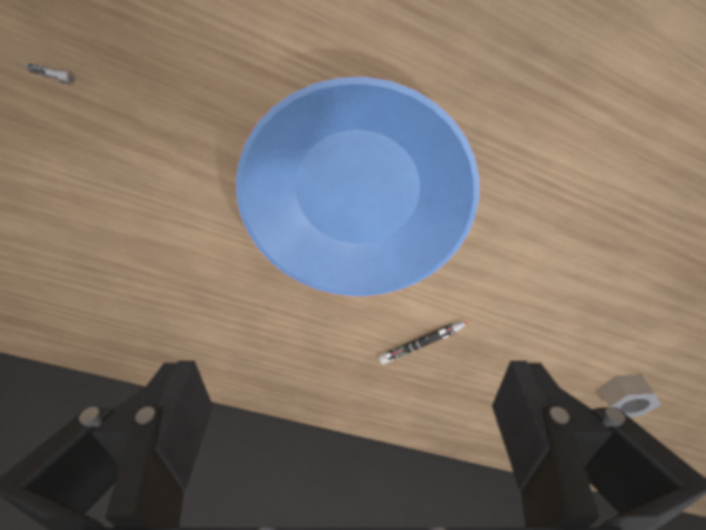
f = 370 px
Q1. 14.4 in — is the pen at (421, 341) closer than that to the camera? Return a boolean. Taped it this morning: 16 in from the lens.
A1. false

